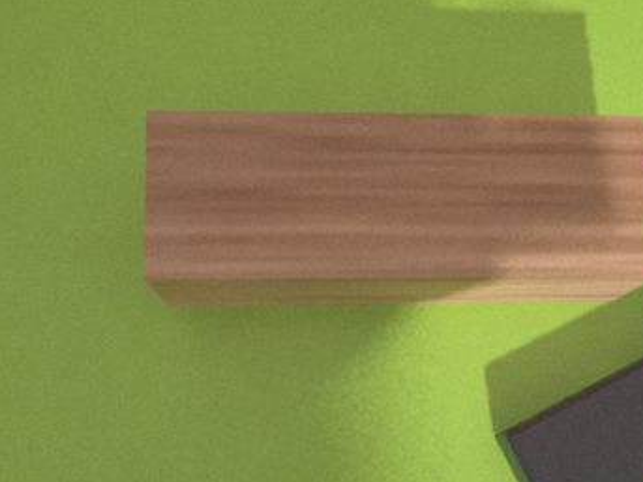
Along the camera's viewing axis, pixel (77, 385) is 7.5 inches out.
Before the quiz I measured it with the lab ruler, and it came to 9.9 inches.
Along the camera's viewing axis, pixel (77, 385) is 9.9 inches out.
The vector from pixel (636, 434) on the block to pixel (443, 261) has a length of 2.9 inches.
